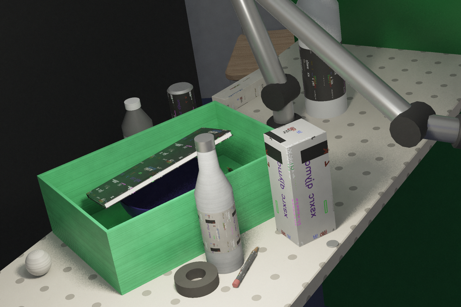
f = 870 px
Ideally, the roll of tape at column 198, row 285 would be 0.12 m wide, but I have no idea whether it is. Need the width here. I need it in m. 0.07 m
